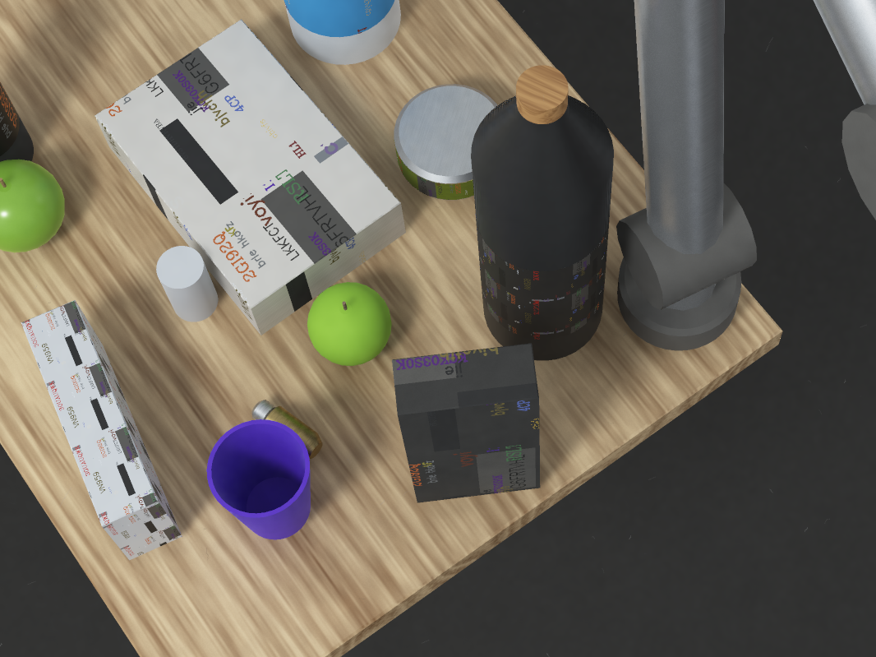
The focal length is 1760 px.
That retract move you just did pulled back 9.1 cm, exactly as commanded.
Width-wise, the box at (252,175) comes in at 14 cm.
